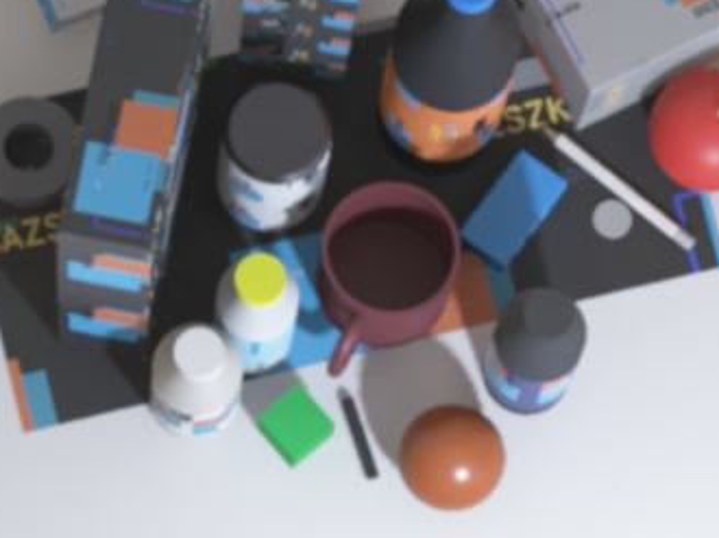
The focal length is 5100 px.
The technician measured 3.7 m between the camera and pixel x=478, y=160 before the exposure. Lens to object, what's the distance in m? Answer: 3.7 m.
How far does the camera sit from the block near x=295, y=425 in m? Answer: 3.61 m.
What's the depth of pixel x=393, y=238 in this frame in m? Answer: 3.68 m.
